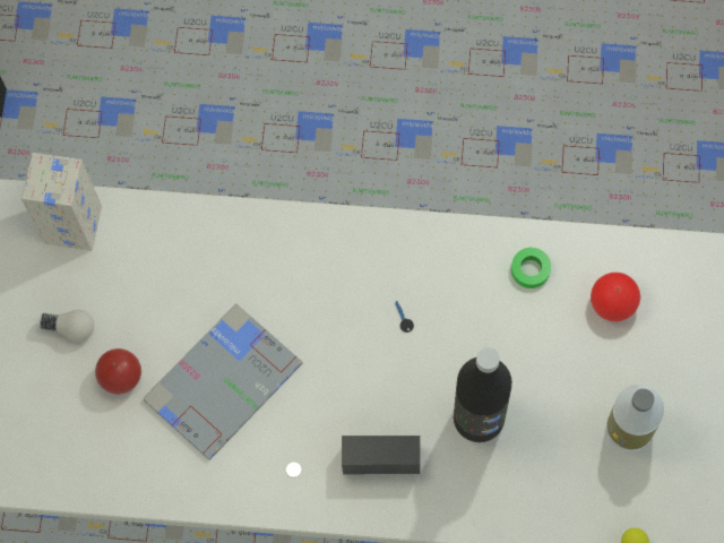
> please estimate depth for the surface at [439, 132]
Roughly 12 ft from the viewpoint.
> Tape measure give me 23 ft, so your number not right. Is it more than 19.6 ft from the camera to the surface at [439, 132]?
Yes.
